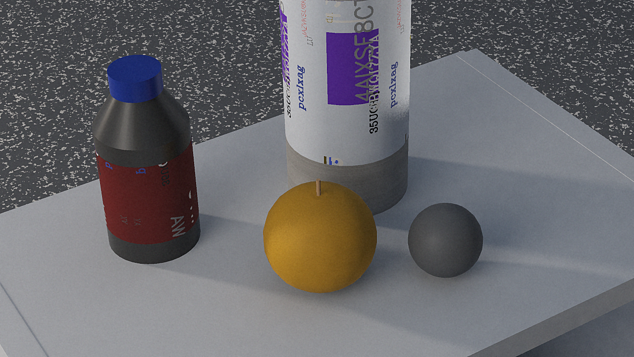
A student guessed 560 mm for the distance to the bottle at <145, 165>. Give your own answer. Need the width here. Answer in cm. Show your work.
Depth ~ 75.0 cm
Endpoints: (97, 165), (192, 152)
Size in the image = sqrt((192 - 97)**2 + (165 - 152)**2) = 96 px
Focal length ~ 1320 px
True size = depth * size in the image / focal length = 75.0 * 96 / 1320 = 5.5 cm
